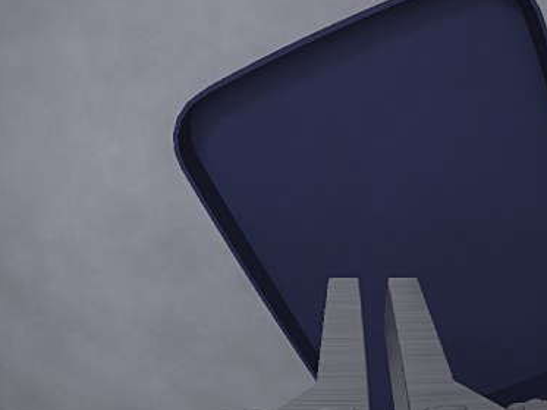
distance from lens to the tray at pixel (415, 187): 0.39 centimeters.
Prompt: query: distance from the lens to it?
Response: That 0.39 centimeters doesn't fit this picture. I'd estimate 22.5 centimeters.

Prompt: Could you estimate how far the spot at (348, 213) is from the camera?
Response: 23.6 centimeters

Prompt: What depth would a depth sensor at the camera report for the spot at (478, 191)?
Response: 22.1 centimeters

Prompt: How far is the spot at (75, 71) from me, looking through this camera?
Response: 22.9 centimeters

